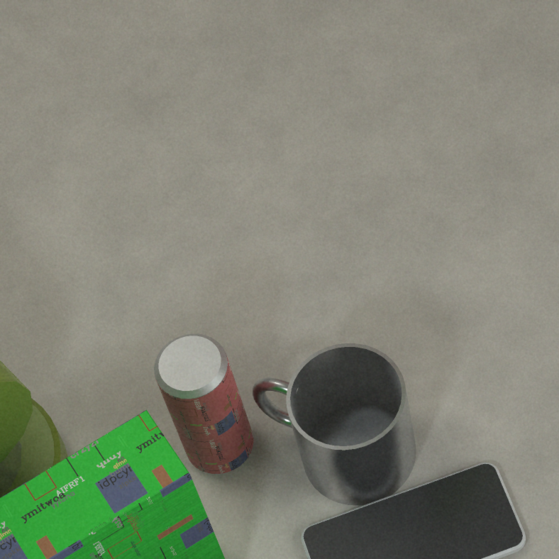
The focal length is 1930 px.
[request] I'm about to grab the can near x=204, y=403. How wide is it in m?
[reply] Maybe 0.05 metres.
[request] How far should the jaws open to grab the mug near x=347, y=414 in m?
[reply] It's about 0.09 metres across.
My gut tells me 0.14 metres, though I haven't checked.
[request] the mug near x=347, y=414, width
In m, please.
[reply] roughly 0.09 metres
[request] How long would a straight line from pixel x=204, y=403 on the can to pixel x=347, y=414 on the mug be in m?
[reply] Close to 0.15 metres.
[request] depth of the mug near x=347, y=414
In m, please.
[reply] About 1.5 metres from the camera.
